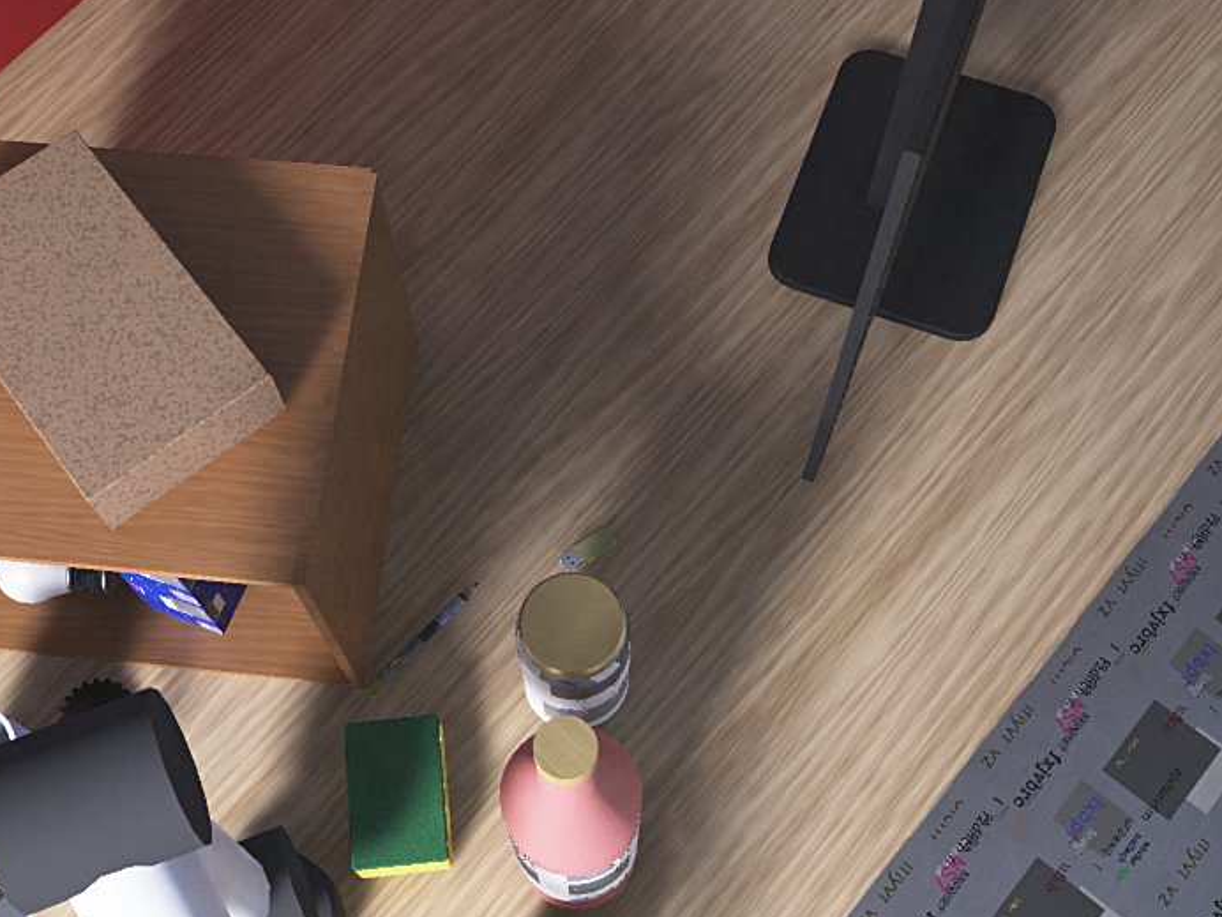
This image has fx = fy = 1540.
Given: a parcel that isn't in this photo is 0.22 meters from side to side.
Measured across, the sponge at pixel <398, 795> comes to 0.06 meters.
